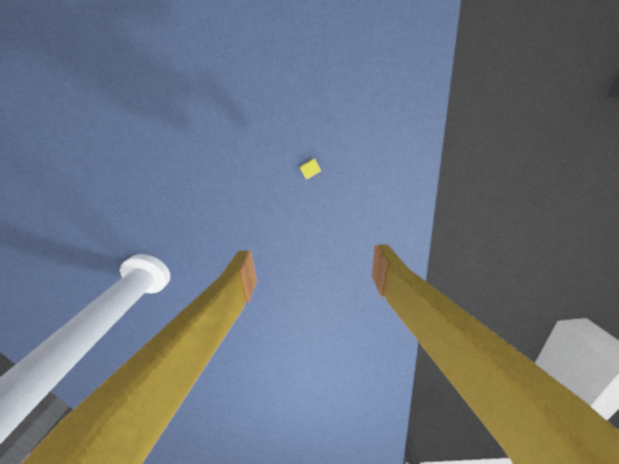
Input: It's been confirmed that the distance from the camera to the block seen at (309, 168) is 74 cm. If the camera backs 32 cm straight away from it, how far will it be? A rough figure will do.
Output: It works out to 106 cm.
